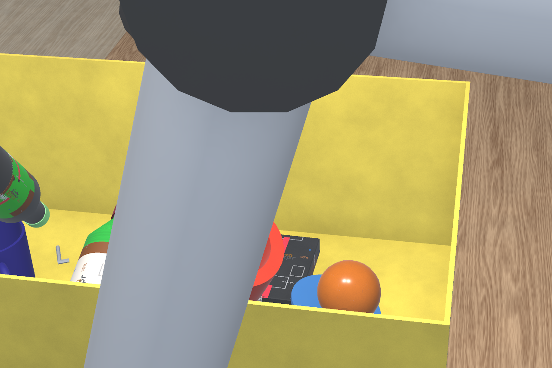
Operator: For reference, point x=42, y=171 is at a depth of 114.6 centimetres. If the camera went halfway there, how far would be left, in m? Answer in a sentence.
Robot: That would be 0.573m.
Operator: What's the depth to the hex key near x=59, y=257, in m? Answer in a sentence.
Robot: The hex key near x=59, y=257 has a depth from the camera of 1.086m.
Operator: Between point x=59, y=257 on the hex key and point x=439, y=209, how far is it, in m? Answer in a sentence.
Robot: From point x=59, y=257 on the hex key to point x=439, y=209 it is 0.423m.
